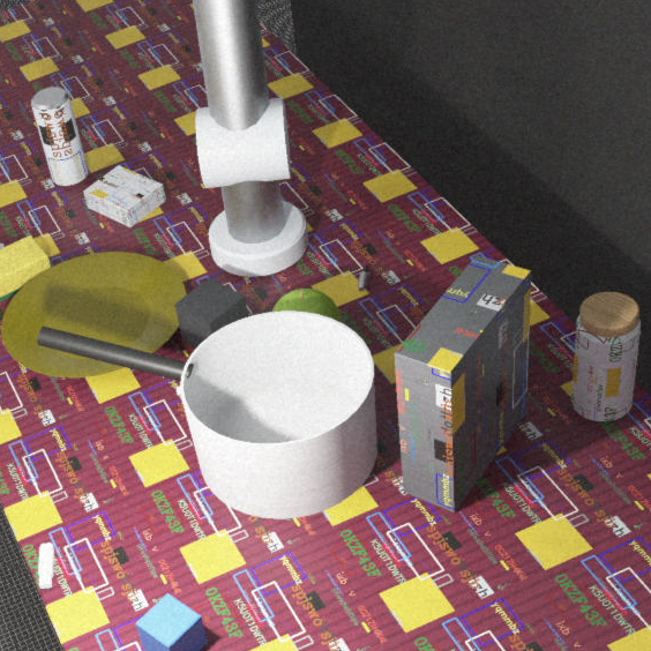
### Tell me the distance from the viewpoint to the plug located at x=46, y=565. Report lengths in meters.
1.37

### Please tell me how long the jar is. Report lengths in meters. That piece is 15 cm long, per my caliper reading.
0.15

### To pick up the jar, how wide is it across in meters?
0.06

